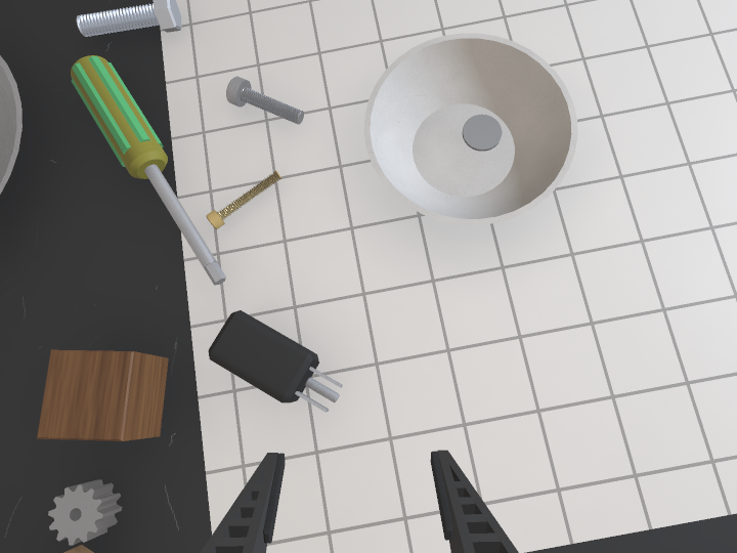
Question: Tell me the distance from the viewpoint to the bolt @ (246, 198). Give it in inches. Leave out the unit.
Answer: 11.2

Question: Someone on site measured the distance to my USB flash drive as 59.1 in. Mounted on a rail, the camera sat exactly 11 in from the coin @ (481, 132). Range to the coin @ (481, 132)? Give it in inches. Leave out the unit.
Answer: 11

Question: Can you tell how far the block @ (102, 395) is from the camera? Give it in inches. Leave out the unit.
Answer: 8.9

